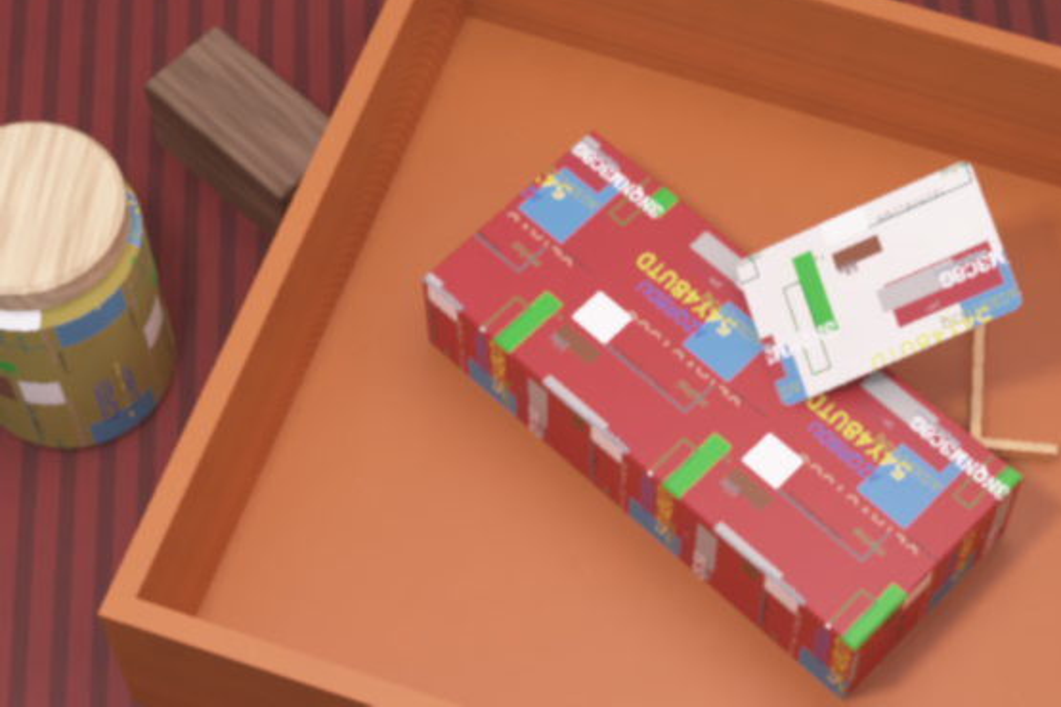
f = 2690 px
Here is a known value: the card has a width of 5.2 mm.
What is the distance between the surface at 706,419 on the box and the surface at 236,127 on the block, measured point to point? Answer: 20.2 cm.
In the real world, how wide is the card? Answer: That 5.2 mm doesn't fit this picture. I'd estimate 5.2 cm.
